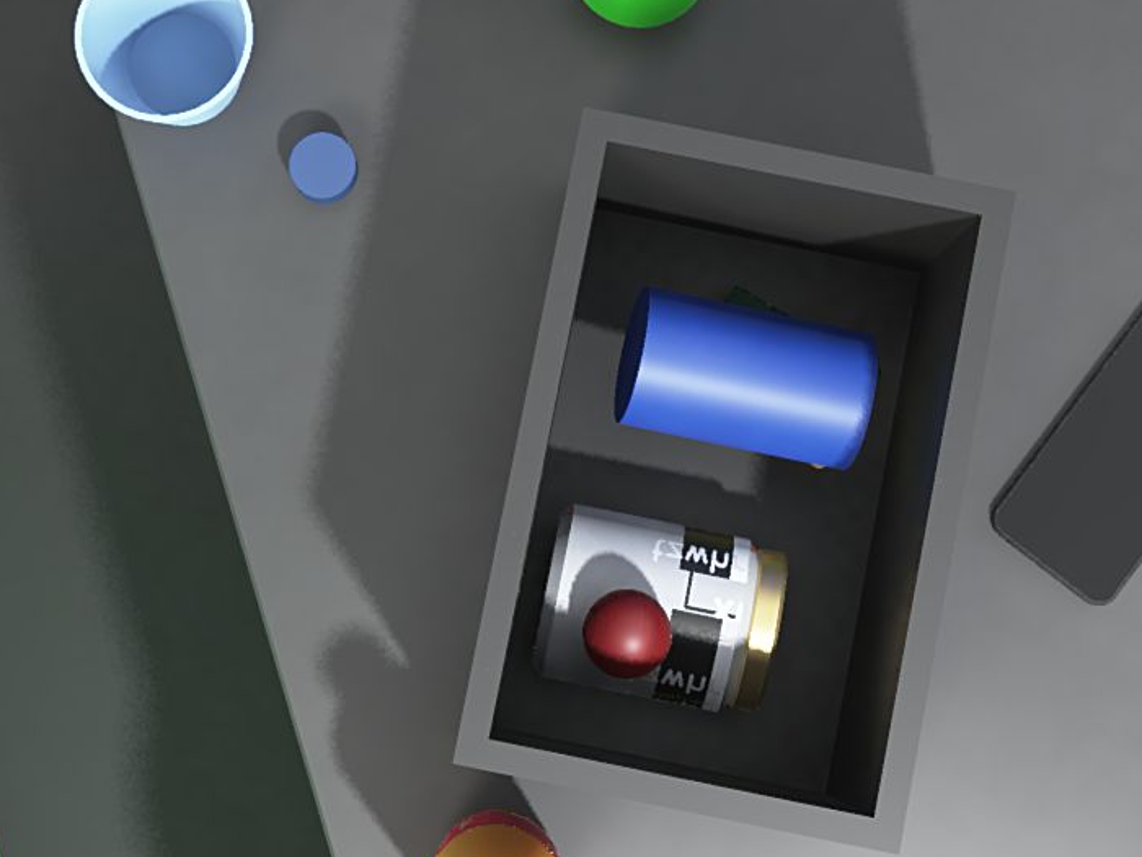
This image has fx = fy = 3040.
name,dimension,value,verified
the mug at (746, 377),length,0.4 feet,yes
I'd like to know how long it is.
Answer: 0.4 feet.
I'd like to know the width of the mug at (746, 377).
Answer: 0.2 feet.
